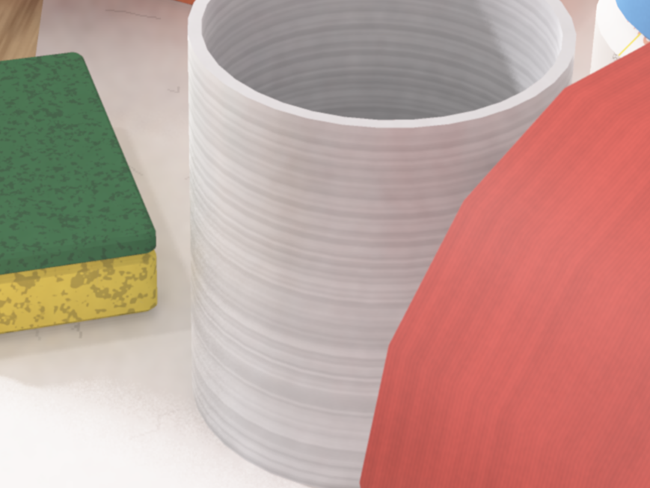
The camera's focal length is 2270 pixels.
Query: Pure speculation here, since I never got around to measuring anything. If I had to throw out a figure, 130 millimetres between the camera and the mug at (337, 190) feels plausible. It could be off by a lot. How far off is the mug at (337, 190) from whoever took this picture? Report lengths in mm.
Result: around 472 millimetres
